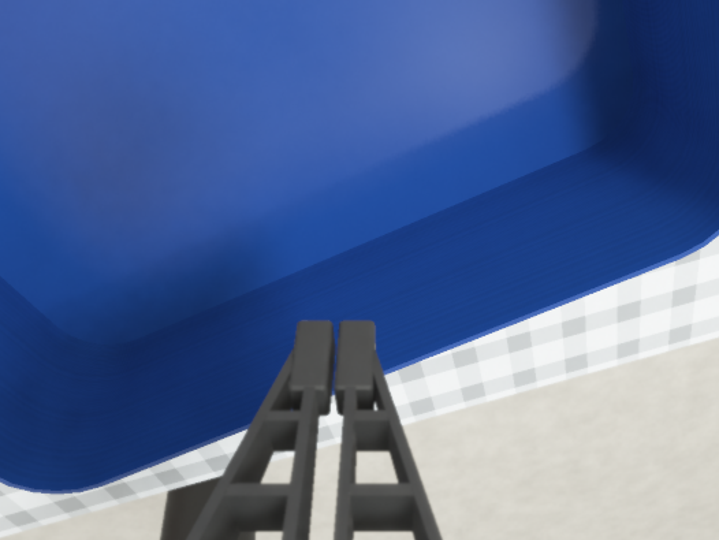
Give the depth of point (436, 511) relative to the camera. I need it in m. 1.708 meters
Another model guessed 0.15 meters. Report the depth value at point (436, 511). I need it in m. 1.708 meters
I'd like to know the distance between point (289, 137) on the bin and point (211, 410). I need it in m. 0.098 meters
